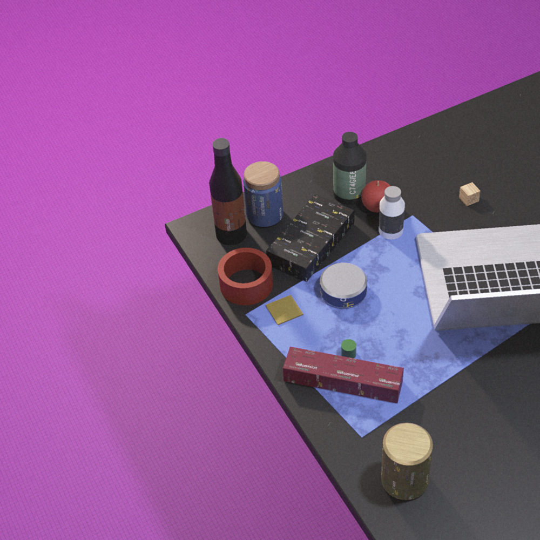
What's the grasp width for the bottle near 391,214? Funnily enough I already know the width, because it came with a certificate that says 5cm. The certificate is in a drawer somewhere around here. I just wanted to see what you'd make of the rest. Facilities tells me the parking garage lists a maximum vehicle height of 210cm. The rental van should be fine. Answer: 5cm
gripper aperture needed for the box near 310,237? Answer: 11cm
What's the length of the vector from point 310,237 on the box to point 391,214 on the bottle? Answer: 17cm
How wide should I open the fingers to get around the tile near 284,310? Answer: 6cm
